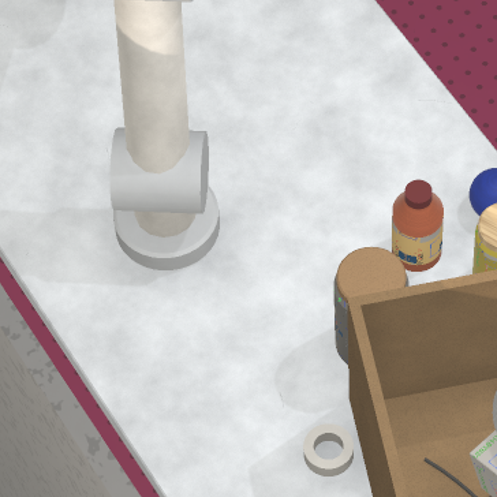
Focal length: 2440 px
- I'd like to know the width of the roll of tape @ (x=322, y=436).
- Around 0.05 meters, I'd say.
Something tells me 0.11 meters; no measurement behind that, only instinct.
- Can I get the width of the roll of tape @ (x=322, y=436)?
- Around 0.05 meters across.
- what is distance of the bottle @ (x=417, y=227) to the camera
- 2.65 meters.
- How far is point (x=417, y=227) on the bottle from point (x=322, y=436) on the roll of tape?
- 0.25 meters
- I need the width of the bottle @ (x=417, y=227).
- 0.05 meters wide.
